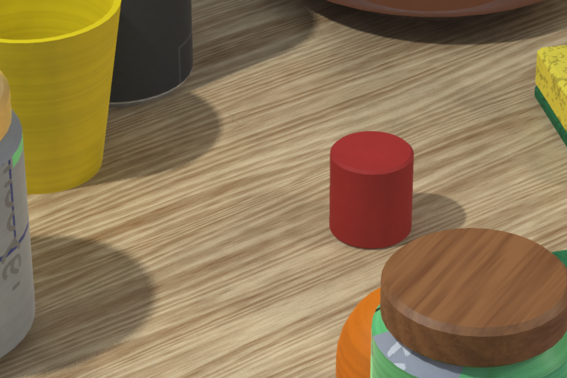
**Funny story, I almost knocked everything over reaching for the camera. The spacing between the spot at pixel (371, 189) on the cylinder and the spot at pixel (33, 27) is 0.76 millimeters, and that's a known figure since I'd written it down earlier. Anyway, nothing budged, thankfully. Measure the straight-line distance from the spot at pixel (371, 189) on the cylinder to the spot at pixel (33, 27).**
It looks closer to 183 millimeters, so I'd double-check that 0.76 millimeters.

